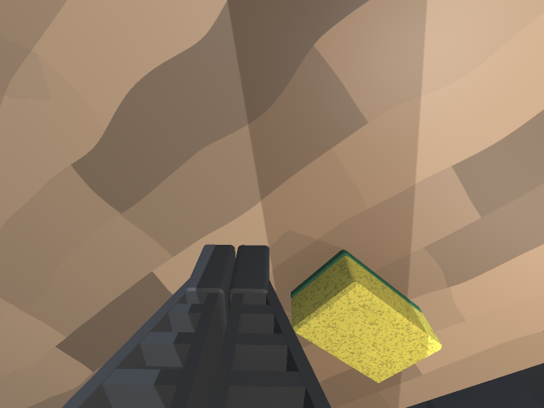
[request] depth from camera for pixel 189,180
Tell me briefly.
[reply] Pixel 189,180 sits about 16cm away.
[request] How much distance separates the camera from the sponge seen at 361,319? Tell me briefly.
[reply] I'd estimate 16.1cm.
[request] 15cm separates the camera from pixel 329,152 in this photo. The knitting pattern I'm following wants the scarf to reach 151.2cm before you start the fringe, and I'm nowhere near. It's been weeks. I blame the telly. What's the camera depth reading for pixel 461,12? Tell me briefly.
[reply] That's 11.9cm.
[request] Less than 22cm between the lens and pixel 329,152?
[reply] yes
